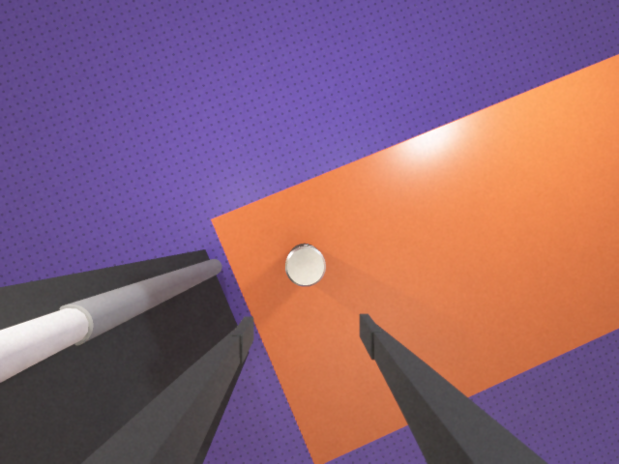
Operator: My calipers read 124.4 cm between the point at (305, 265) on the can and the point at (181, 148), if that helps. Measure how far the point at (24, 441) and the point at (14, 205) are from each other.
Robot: 153.2 cm
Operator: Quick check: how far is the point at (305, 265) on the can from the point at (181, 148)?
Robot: 124.4 cm
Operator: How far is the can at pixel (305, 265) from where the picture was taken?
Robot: 41.6 cm
